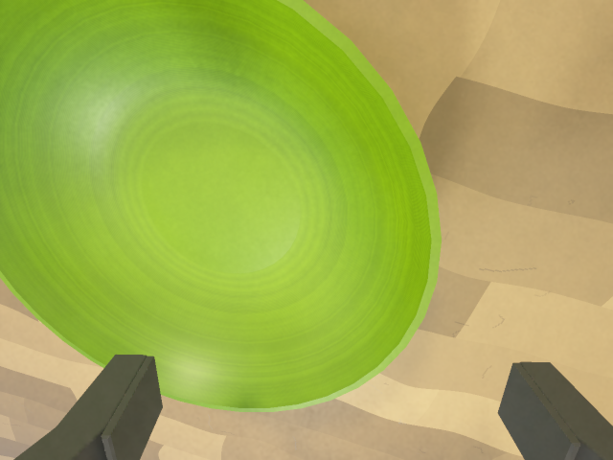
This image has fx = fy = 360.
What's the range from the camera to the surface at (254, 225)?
Approximately 171 mm.
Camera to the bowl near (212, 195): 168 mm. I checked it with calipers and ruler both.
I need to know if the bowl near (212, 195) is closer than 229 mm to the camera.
yes
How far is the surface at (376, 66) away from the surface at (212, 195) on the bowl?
I get 89 mm.
